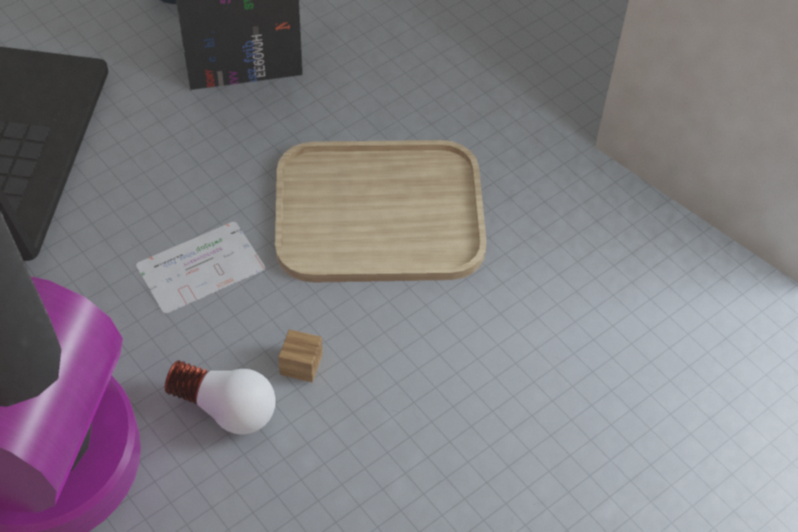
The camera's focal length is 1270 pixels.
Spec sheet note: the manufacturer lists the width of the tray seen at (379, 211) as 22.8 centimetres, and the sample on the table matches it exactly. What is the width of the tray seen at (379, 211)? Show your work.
Physical size ≈ 22.8 cm (given)
There's nothing to calculate: the width is 22.8 cm.
